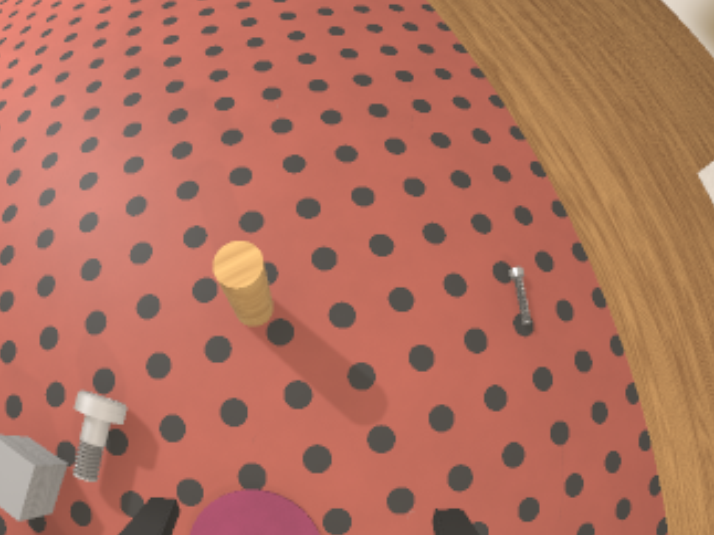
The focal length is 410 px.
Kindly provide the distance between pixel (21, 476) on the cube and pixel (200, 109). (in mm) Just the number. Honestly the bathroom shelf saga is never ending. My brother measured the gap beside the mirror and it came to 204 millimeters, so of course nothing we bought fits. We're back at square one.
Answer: 351
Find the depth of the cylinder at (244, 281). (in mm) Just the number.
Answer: 220
